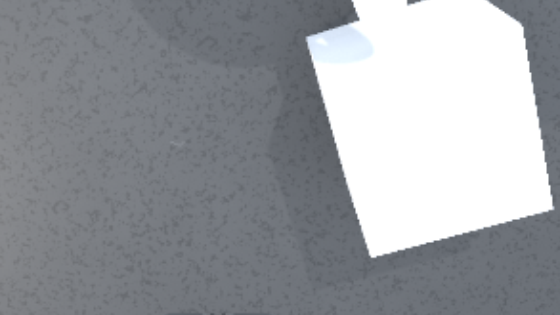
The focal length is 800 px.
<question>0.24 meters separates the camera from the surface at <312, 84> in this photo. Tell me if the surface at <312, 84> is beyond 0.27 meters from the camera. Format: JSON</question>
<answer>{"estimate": false}</answer>
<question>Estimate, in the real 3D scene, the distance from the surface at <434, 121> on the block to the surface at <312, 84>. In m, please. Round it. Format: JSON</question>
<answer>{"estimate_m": 0.05}</answer>
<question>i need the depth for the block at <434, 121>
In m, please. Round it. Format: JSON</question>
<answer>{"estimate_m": 0.2}</answer>
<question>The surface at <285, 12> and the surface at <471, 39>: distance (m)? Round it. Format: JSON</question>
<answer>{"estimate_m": 0.06}</answer>
